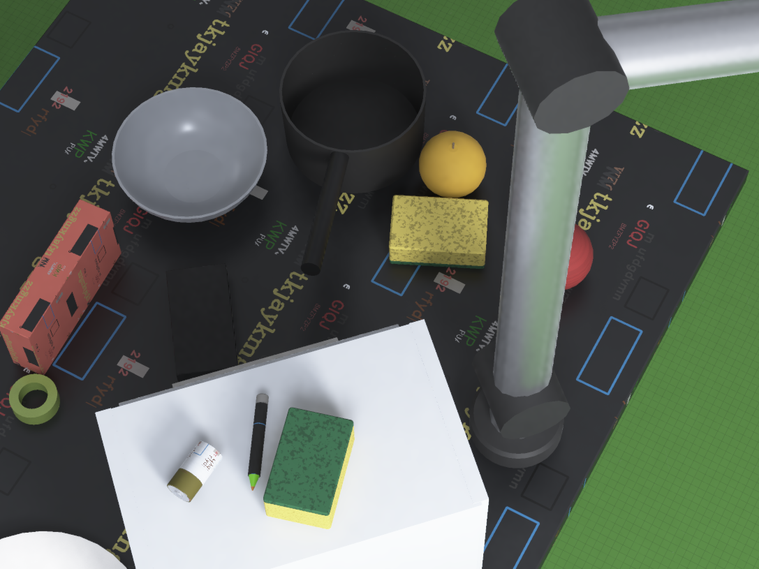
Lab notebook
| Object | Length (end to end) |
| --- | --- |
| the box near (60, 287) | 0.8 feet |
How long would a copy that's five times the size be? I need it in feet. 4 feet
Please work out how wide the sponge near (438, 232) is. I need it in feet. 0.4 feet
